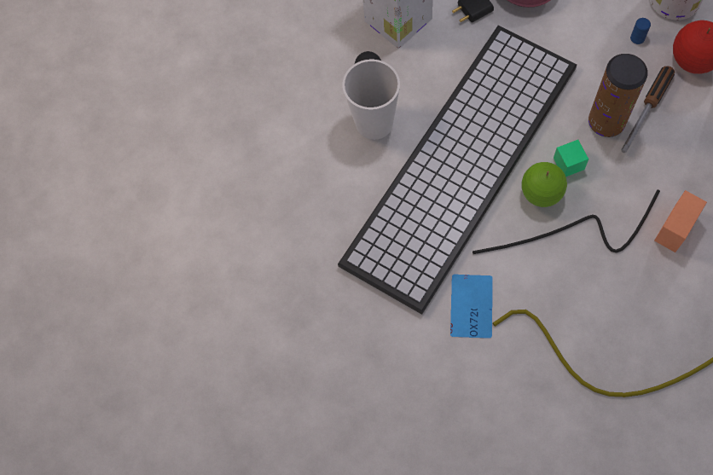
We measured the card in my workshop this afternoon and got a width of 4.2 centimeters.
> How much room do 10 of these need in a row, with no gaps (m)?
0.42 m
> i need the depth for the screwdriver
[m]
1.012 m
